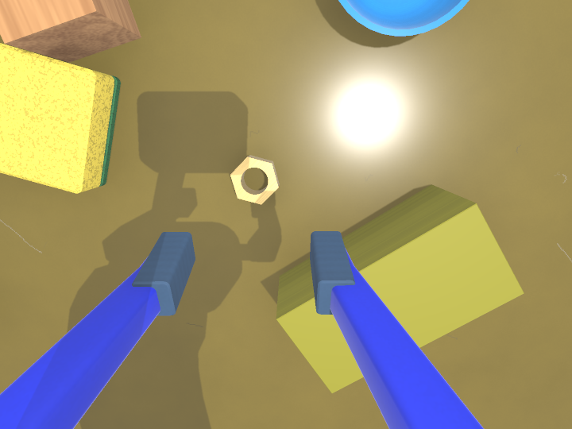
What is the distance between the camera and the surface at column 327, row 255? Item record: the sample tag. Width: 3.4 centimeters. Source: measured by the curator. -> Maybe 9.4 centimeters.
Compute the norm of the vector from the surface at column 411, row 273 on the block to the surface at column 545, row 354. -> About 16.1 centimeters, straight-line.
